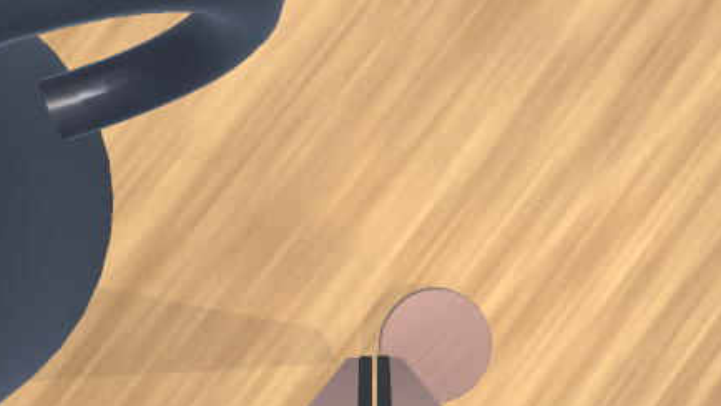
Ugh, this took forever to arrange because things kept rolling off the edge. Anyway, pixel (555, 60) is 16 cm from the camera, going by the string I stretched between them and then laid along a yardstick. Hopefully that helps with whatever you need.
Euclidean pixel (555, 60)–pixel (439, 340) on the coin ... 6 cm
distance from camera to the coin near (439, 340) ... 16 cm
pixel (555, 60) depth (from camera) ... 16 cm
